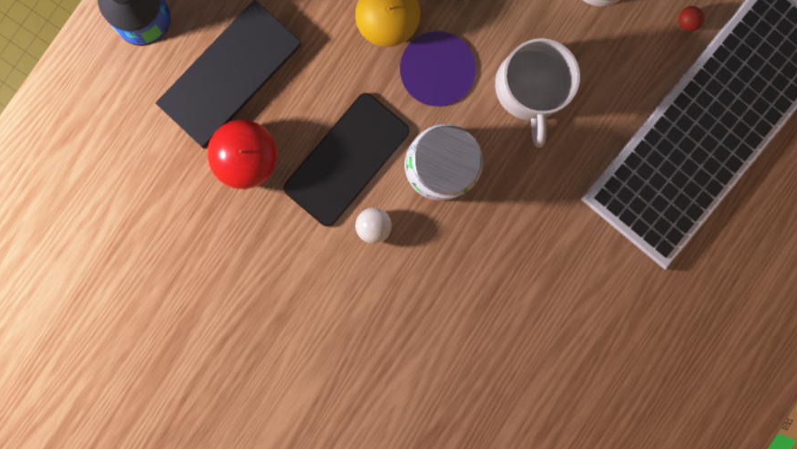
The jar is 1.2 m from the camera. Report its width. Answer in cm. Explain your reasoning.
Distance = 120.0 cm, as given
Edges: (416, 190), (471, 135)
Apparent span = √((471 − 416)² + (190 − 135)²) = 78 px
Focal length ≈ 1350 px
True span = distance × apparent span ÷ focal length = 120.0 × 78 ÷ 1350 = 6.9 cm
